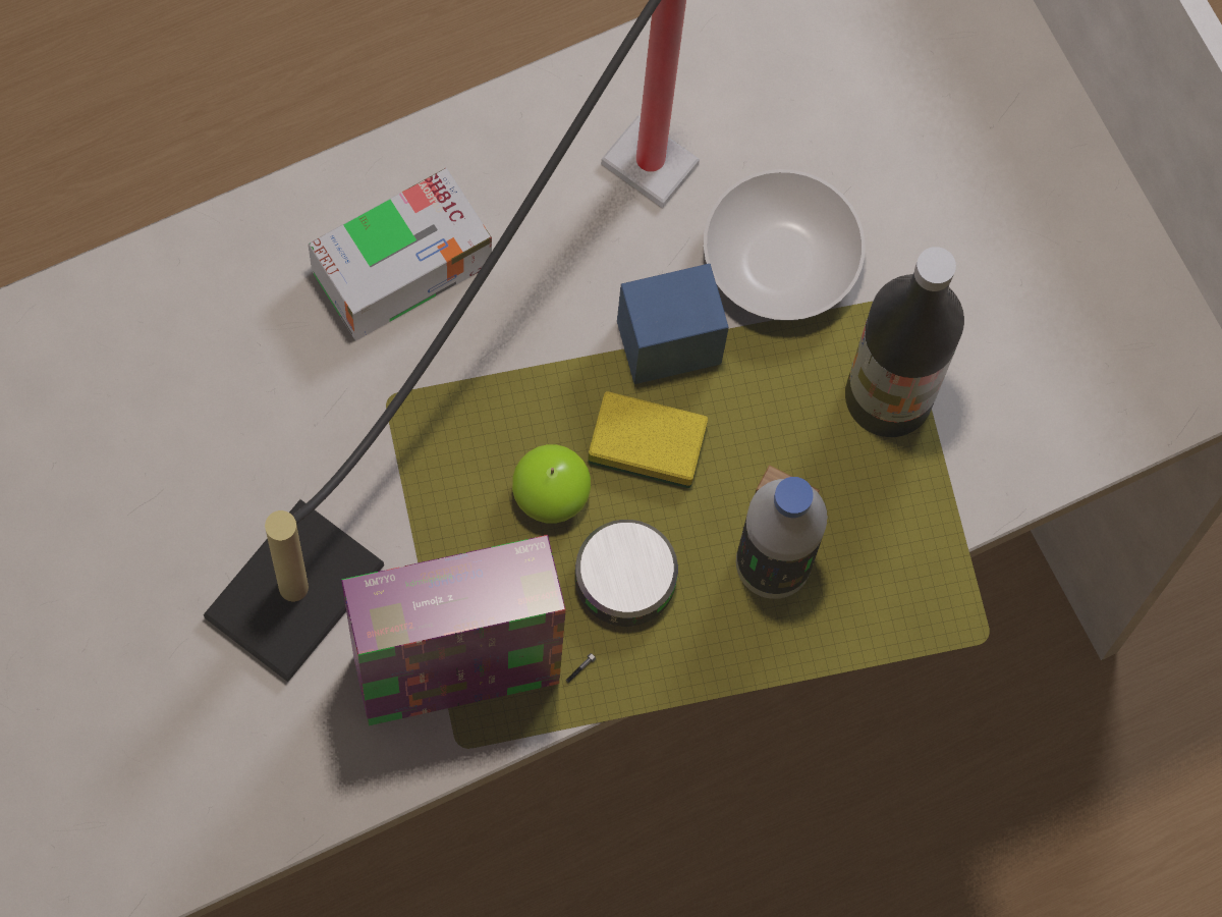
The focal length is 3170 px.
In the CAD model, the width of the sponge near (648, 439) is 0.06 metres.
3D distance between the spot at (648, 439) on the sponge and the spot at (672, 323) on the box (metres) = 0.1
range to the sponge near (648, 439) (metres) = 2.52
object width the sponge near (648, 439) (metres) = 0.06
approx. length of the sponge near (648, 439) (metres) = 0.08
